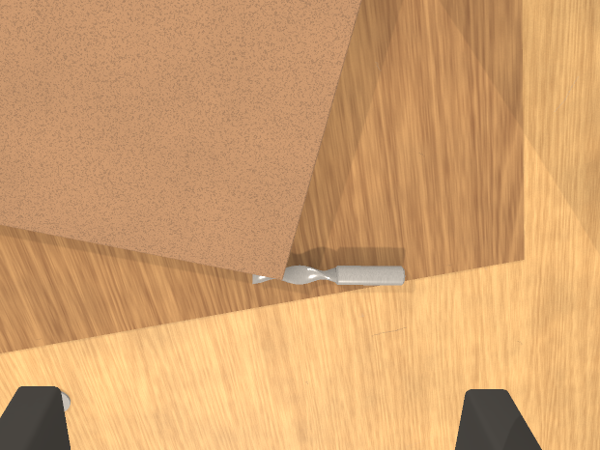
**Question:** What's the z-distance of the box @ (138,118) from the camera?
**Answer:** Roughly 310 millimetres.

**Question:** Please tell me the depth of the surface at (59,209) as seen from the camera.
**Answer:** Looks like 329 millimetres.

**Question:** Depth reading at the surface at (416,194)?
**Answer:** Close to 369 millimetres.

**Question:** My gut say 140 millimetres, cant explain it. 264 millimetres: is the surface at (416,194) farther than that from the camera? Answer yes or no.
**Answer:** yes

